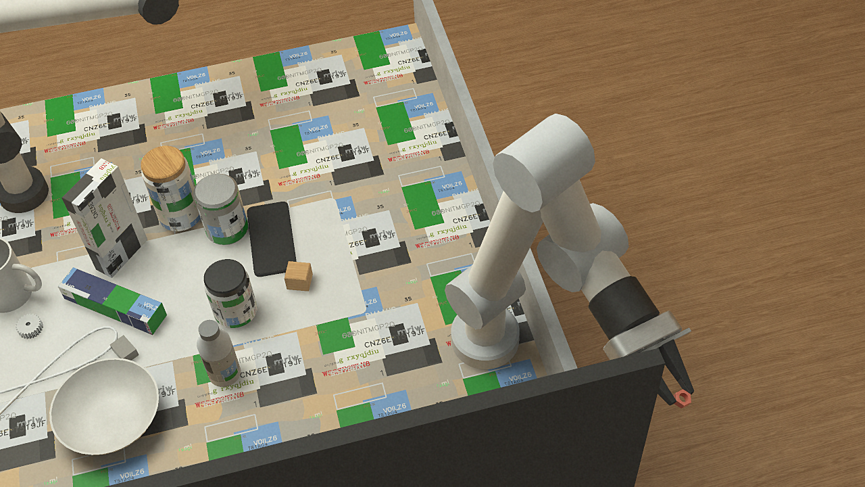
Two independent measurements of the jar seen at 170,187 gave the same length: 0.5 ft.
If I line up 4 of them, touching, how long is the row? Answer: That comes to 2 ft.
